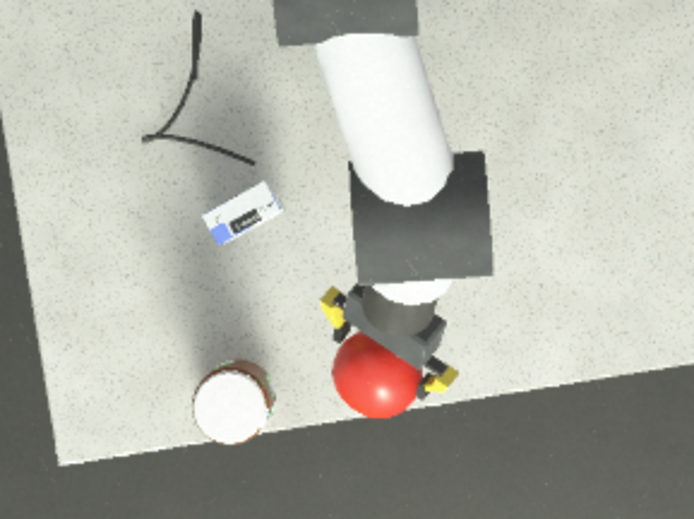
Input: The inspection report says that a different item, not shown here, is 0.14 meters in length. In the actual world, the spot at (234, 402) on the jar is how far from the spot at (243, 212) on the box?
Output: about 0.18 meters
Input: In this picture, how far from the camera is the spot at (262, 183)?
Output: about 2.92 meters
